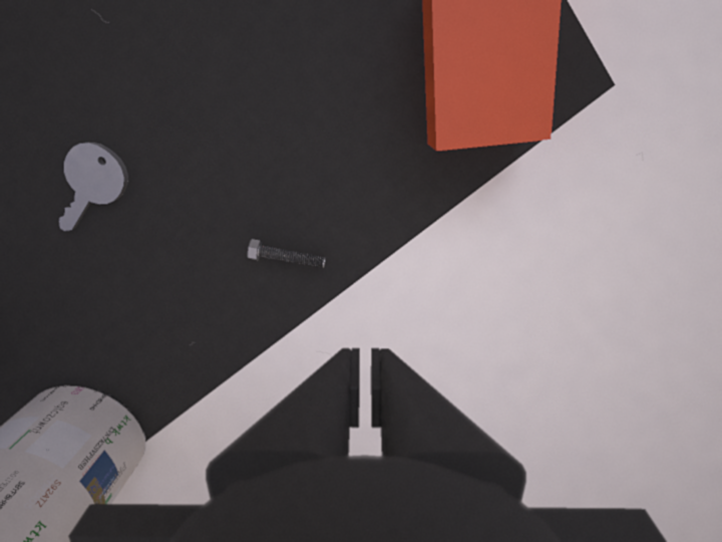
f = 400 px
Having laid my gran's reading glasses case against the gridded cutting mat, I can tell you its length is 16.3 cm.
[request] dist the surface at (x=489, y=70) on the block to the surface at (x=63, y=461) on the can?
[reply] 26.3 cm
